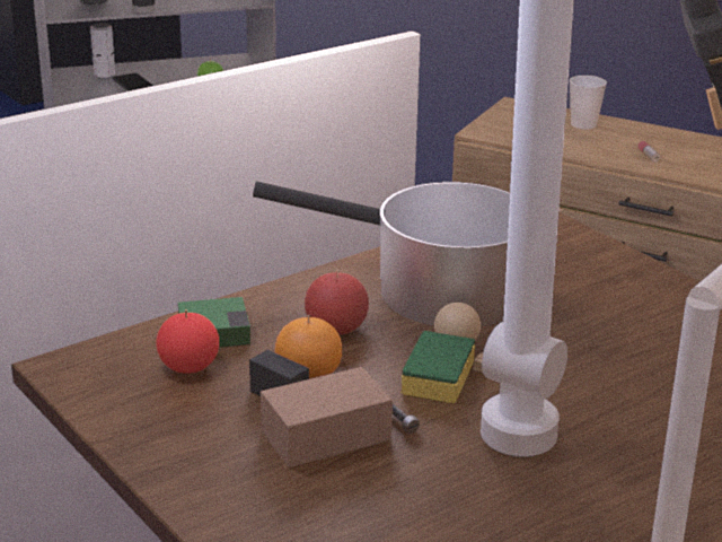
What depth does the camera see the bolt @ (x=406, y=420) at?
1.46 m.
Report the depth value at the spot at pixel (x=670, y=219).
2.72 m.
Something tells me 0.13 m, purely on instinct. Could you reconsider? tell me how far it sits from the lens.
2.72 m.
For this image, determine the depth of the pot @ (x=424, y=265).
1.65 m.
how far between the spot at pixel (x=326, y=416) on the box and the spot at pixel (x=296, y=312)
0.33 m.
